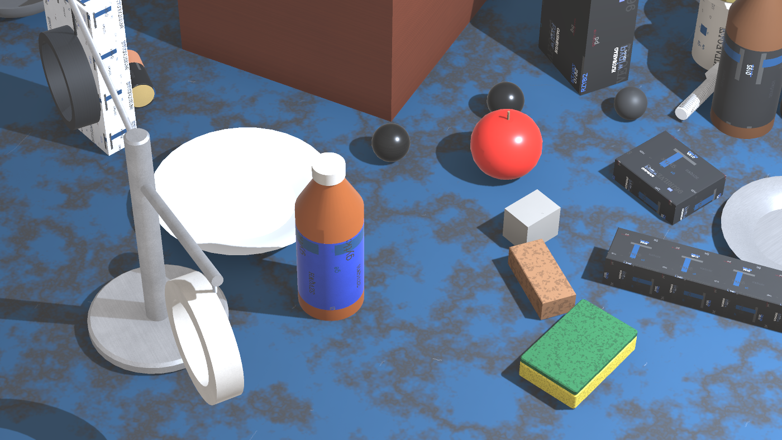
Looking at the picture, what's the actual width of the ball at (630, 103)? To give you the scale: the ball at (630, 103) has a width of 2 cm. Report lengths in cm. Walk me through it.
True span = 2.0 cm (from the question)
There's nothing to calculate: the width is 2.0 cm.
